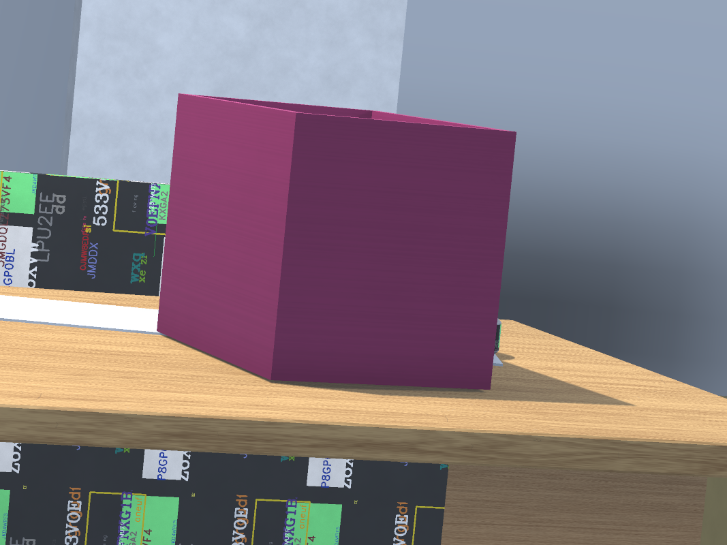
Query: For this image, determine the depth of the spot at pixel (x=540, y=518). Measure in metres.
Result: 5.64 meters
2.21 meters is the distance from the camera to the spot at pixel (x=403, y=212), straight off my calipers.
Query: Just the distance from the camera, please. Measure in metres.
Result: 2.21 meters
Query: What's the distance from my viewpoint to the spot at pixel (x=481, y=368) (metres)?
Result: 2.25 meters
